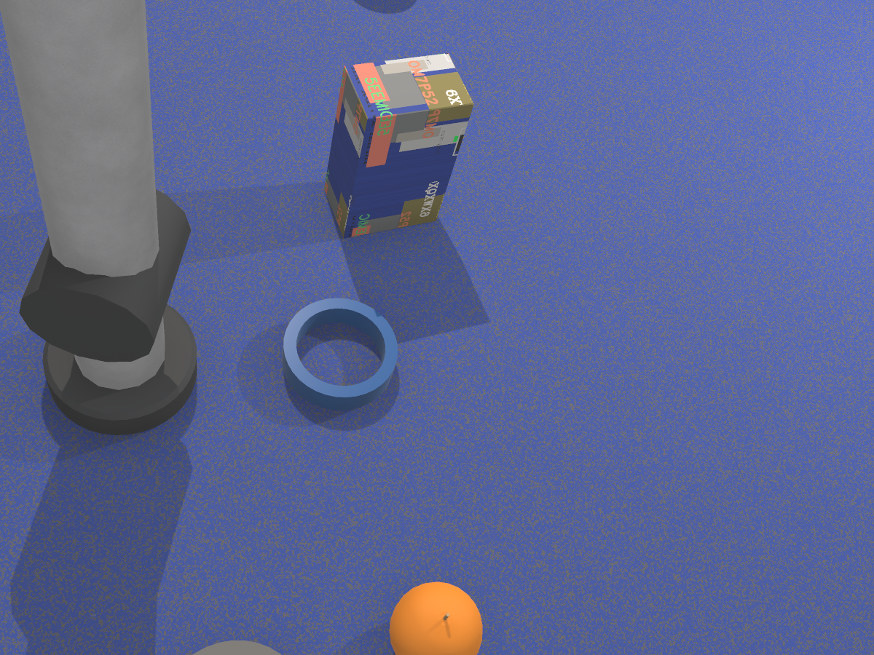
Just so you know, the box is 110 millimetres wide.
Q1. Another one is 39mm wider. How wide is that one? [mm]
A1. 149mm

